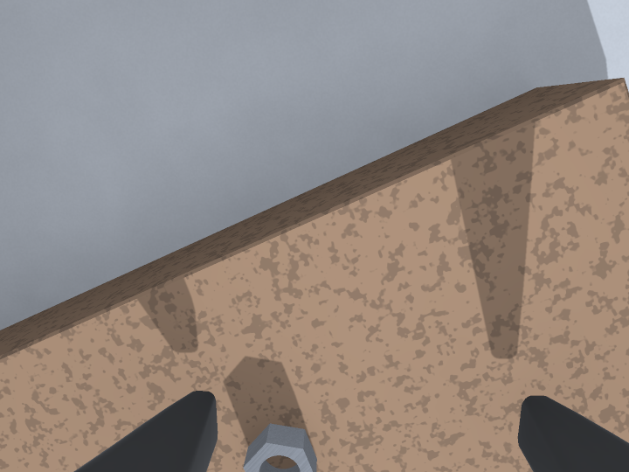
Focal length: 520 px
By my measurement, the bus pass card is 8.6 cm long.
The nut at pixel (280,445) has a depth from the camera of 12.8 cm.
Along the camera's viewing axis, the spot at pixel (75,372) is 13.5 cm out.
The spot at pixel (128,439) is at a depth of 10.4 cm.
